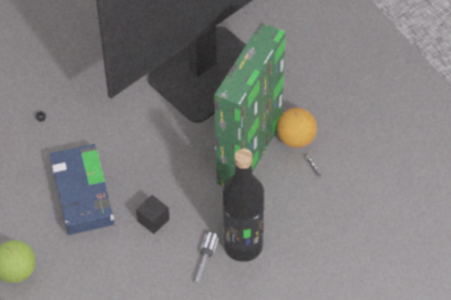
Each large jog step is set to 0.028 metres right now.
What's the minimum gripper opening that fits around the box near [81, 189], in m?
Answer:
approx. 0.09 metres
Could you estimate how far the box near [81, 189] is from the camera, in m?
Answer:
approx. 2.73 metres
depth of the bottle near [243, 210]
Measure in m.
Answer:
approx. 2.53 metres
